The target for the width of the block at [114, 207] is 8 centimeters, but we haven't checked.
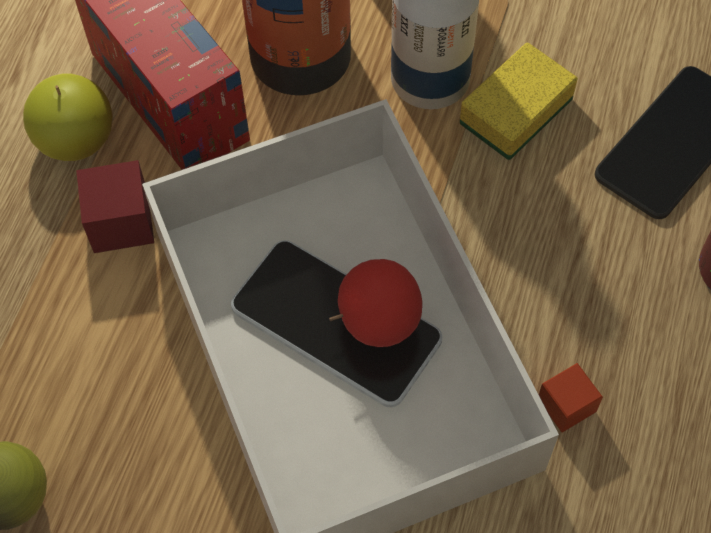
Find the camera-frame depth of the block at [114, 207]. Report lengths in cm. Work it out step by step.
True span: about 5.1 cm
Opposite edges: (80, 212), (147, 201)
Span in pixels = sqrt((147 - 80)^2 + (212 - 201)^2) = 68 px
Focal length: about 1280 px
Distance from the camera = focal length * true span / span in pixels = 1280 * 5.1 / 68 = 96.0 cm
